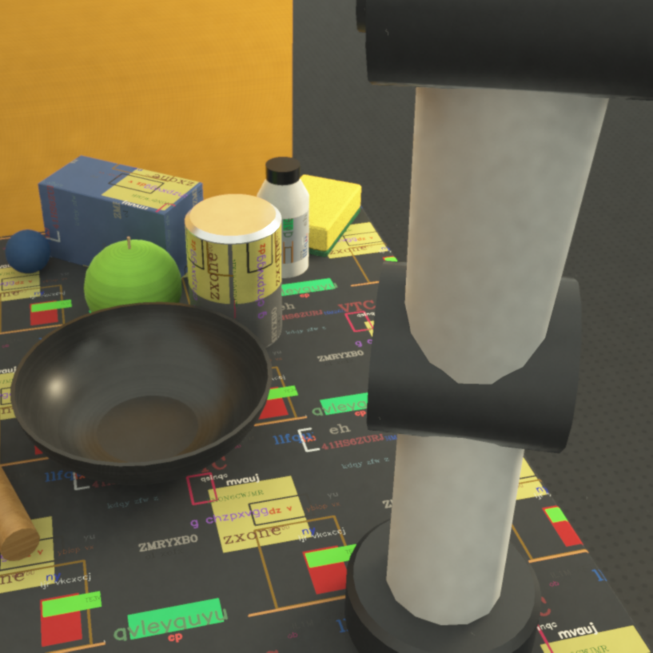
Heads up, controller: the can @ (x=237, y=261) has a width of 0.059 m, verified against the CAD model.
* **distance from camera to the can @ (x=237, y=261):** 0.594 m
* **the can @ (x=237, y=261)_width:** 0.059 m
